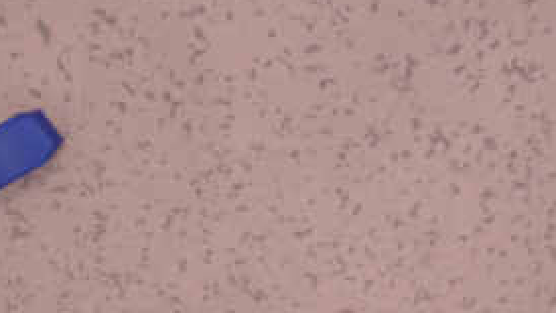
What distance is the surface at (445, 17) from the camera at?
15.8 cm.
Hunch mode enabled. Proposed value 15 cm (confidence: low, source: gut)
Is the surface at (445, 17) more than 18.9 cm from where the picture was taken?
No.
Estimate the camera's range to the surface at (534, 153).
16.9 cm.
